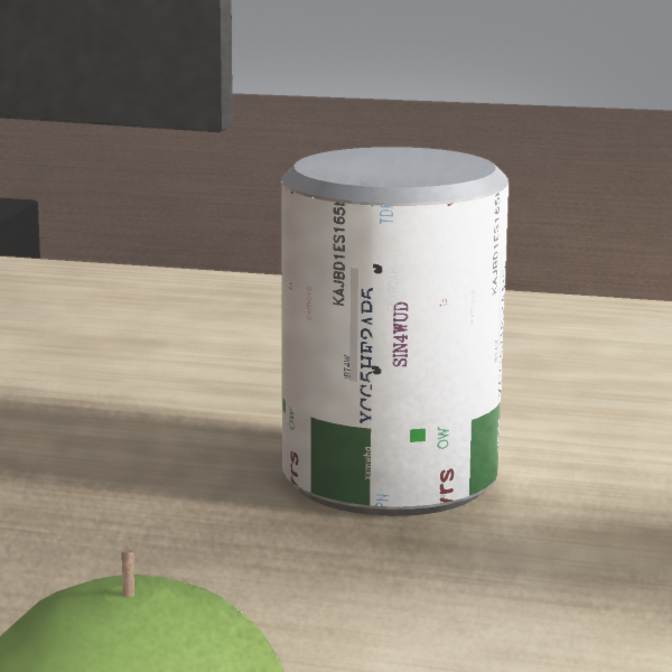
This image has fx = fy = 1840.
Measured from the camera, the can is 580 millimetres away.
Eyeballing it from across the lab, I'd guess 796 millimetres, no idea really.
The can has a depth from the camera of 580 millimetres.
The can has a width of 72 millimetres.
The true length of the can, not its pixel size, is 125 millimetres.
